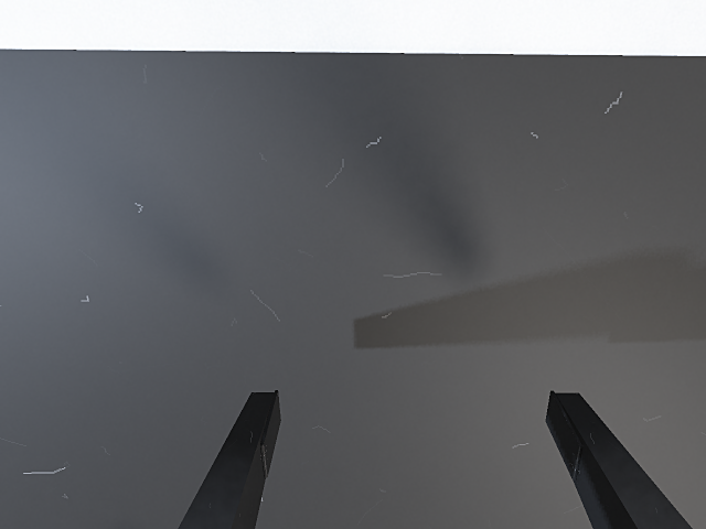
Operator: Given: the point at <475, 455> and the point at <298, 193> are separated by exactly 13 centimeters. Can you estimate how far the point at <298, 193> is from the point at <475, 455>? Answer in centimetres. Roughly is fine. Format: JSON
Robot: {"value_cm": 13}
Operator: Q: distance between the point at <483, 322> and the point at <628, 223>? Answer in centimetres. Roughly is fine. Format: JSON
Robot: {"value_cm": 6}
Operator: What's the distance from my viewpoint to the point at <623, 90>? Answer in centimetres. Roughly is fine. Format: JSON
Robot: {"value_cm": 15}
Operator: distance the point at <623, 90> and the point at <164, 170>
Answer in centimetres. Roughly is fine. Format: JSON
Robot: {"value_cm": 14}
